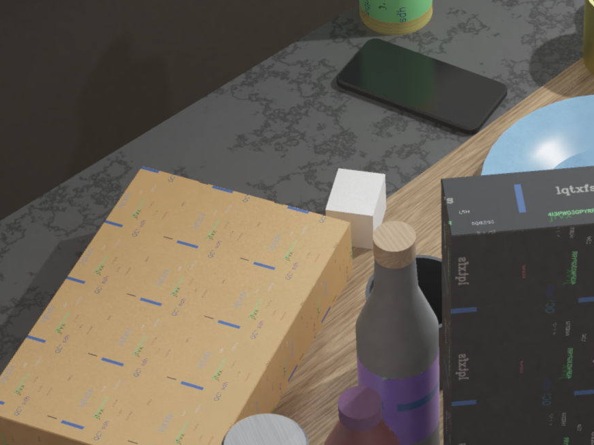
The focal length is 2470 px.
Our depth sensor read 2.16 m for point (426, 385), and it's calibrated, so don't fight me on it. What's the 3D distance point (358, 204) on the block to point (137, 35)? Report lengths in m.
Approx. 0.47 m
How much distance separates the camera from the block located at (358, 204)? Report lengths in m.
Approx. 2.42 m
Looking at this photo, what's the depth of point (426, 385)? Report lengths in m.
2.16 m
